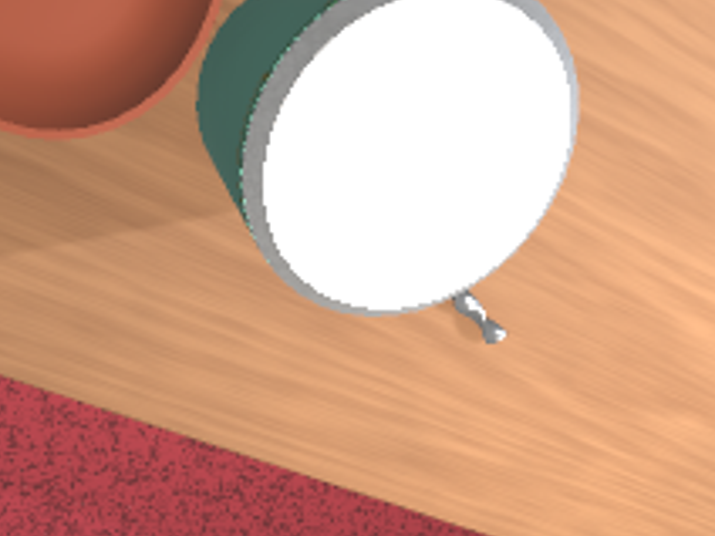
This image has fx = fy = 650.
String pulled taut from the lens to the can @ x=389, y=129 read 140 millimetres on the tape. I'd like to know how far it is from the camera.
140 millimetres.
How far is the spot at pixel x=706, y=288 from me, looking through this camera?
Approximately 318 millimetres.
